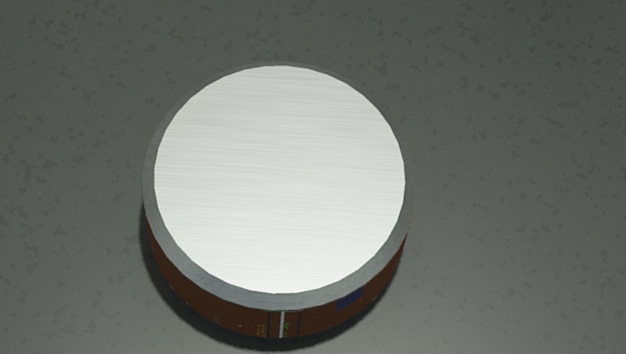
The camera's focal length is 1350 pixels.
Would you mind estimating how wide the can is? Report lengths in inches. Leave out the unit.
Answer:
3.3
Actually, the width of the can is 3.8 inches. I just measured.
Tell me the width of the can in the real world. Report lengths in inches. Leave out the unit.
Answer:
3.8
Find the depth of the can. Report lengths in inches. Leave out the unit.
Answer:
18.8
